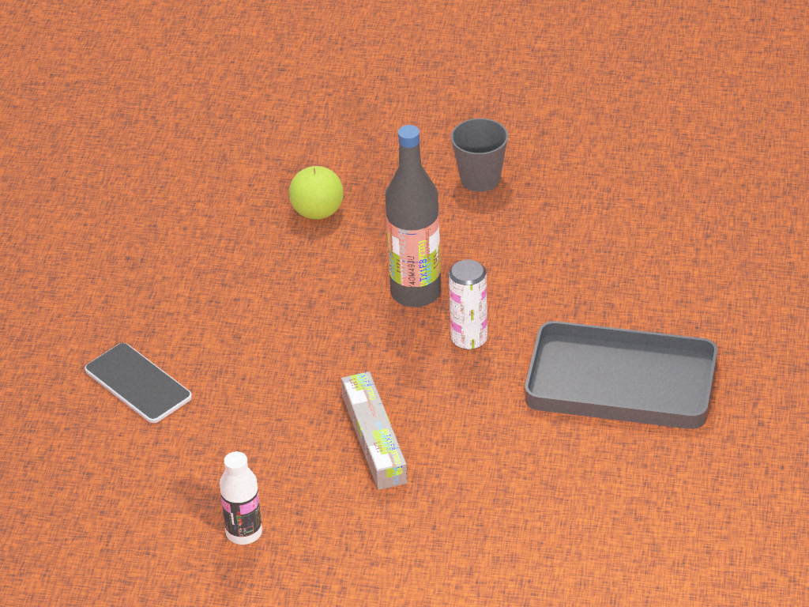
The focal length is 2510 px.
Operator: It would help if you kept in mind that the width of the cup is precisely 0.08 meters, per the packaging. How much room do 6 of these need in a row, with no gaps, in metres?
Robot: 0.48 meters
